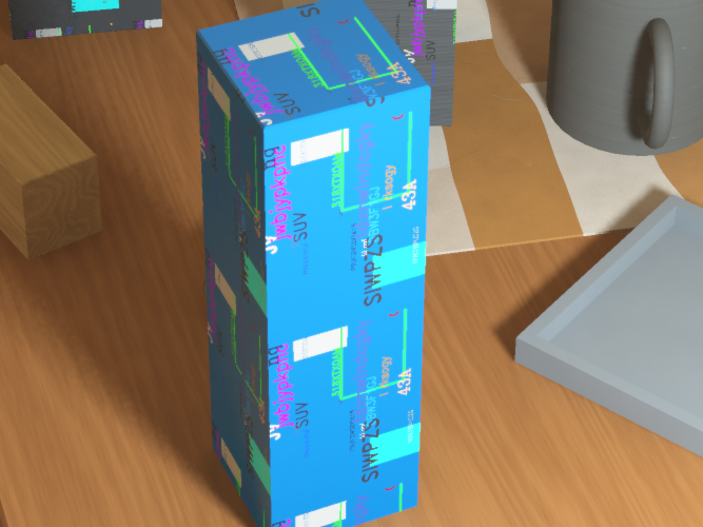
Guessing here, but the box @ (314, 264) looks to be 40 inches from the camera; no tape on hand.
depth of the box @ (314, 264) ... 37 inches
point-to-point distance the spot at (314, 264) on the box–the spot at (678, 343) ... 9.6 inches
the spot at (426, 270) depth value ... 45.8 inches
